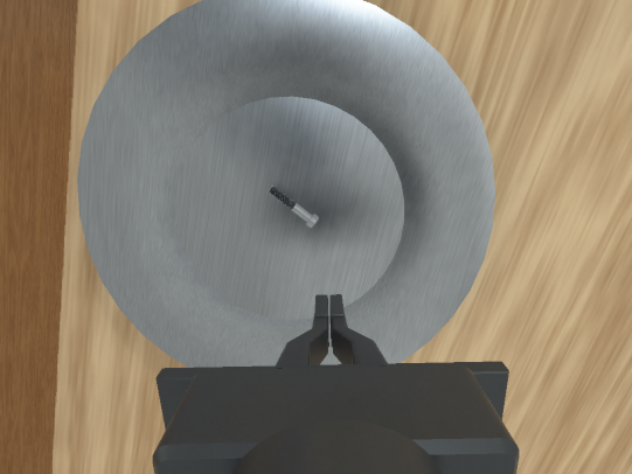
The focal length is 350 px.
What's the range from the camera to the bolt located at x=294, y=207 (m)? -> 0.226 metres
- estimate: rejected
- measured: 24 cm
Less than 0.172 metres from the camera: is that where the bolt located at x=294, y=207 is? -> No
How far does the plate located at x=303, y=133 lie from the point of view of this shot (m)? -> 0.234 metres
